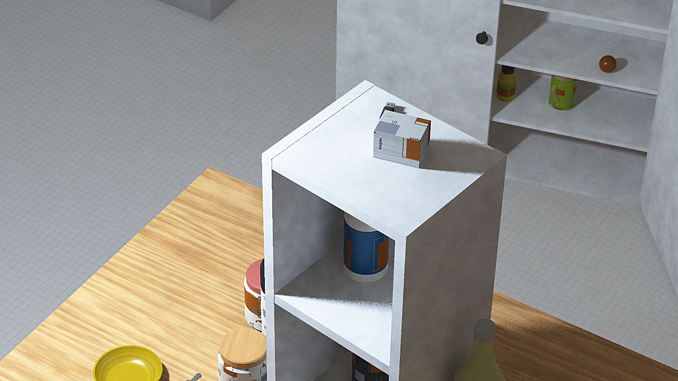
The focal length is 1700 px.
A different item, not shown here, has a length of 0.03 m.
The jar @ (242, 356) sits 2.58 m from the camera.
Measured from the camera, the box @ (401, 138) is 2.25 m away.
